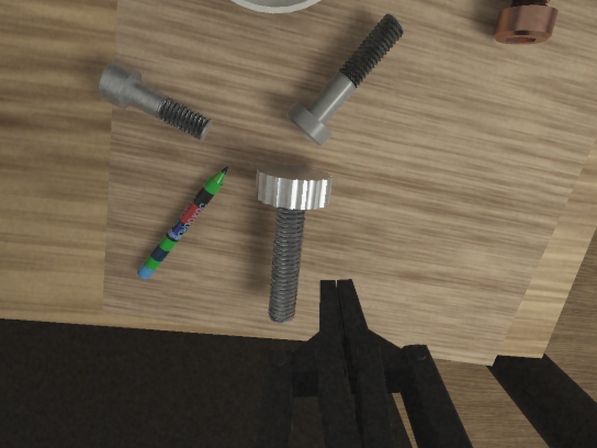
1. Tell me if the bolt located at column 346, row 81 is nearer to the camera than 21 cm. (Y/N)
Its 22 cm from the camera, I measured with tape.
N
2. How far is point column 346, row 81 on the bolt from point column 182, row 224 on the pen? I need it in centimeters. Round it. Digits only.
16
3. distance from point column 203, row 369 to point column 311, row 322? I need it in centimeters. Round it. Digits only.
51
